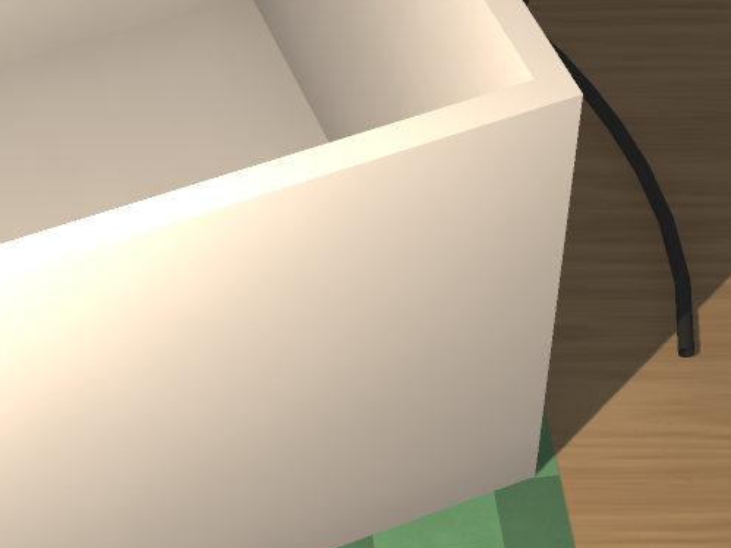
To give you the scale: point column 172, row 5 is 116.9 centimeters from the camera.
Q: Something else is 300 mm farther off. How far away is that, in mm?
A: 1469 mm
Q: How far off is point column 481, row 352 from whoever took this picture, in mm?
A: 884 mm
